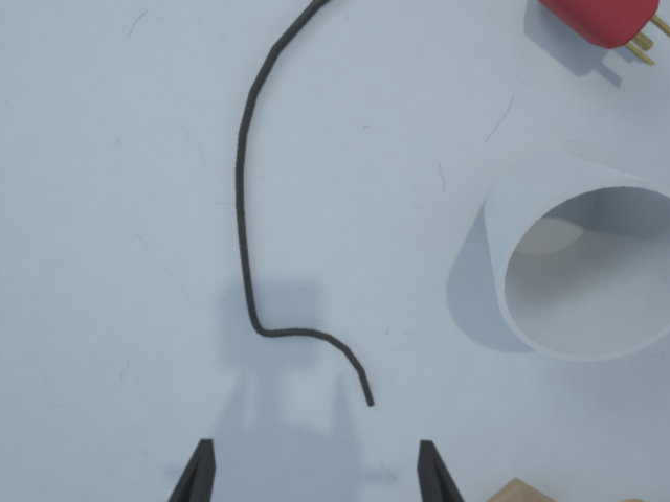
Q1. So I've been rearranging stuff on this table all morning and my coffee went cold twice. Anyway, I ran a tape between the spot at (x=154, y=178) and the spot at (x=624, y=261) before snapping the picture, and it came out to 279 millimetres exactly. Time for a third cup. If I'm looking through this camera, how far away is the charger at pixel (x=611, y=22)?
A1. approximately 276 millimetres

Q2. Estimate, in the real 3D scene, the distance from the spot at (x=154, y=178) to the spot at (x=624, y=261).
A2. 279 millimetres

